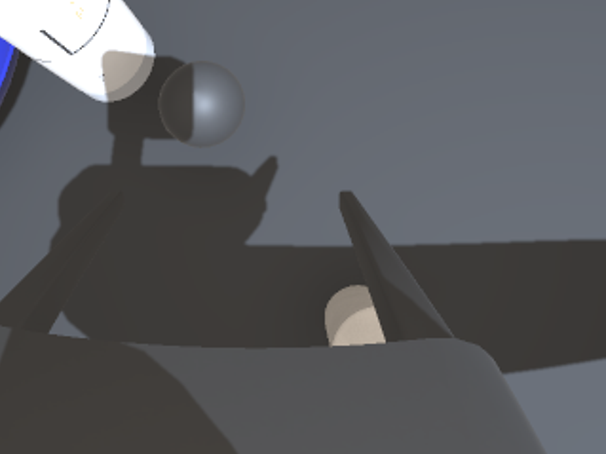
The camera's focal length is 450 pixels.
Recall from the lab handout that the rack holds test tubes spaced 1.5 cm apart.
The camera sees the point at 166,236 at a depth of 23.1 cm.
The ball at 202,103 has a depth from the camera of 19 cm.
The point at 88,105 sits 23.2 cm from the camera.
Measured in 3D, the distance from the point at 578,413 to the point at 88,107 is 34.6 cm.
